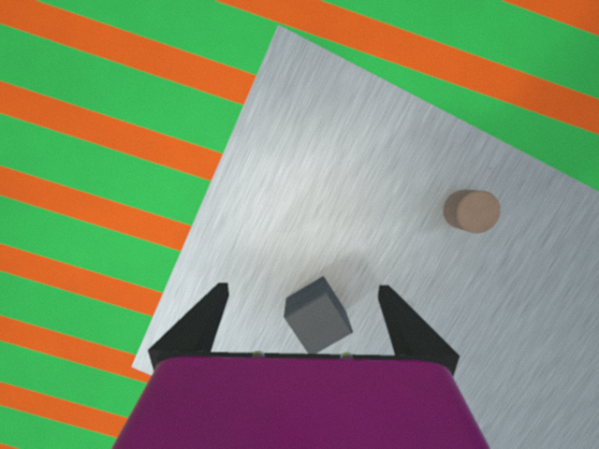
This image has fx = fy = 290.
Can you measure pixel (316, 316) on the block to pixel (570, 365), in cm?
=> roughly 21.6 cm
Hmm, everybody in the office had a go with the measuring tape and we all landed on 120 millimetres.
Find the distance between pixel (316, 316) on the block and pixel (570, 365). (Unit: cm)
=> From what you told me, 12 cm.
